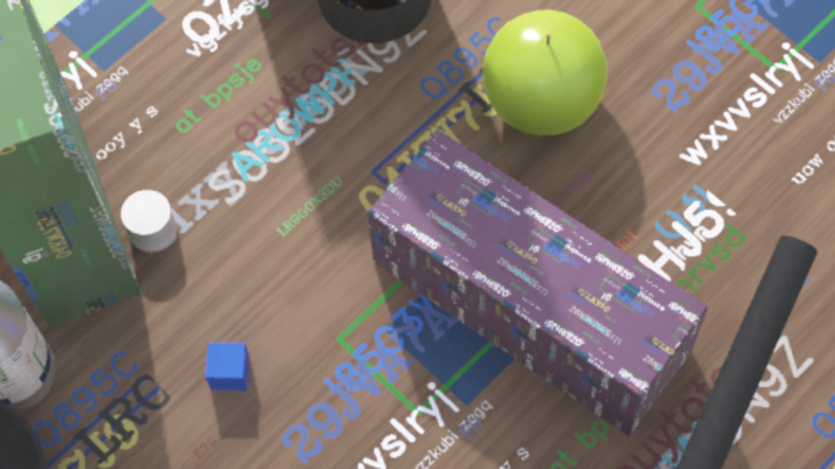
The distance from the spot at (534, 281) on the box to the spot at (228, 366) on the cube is 19cm.
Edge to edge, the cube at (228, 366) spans 2.5cm.
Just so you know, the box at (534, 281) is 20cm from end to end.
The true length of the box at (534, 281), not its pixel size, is 20cm.
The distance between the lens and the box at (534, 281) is 95.9cm.
